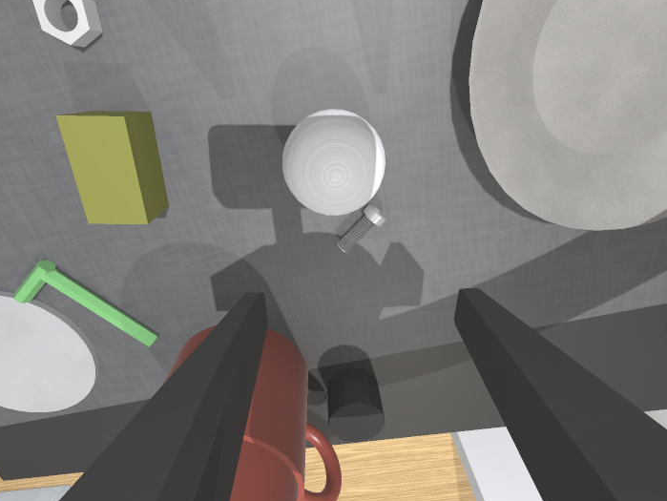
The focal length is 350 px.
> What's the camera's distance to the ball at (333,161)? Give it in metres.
about 0.137 m
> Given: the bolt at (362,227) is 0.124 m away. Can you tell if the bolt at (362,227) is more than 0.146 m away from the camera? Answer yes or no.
no
